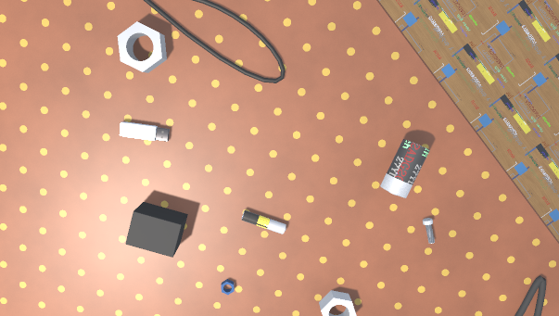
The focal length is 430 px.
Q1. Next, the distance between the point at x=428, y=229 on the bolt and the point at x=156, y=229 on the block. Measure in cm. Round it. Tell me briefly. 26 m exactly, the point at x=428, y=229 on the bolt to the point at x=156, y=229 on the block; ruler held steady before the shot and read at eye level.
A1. 26 m can't be right. It looks like about 26 centimeters.

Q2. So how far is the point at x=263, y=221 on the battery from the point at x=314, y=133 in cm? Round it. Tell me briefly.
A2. I'd say 10 centimeters.

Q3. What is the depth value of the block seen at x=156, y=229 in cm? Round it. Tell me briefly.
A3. Maybe 39 centimeters.

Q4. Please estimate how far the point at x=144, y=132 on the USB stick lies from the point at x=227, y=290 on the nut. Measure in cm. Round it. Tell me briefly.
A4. ~18 centimeters

